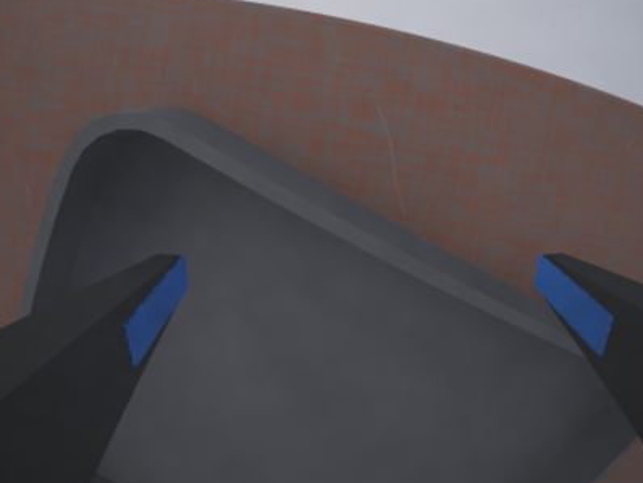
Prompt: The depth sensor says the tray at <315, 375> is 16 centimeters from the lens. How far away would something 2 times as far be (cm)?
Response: 32 centimeters

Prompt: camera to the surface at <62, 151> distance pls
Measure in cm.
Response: ~13.3 centimeters

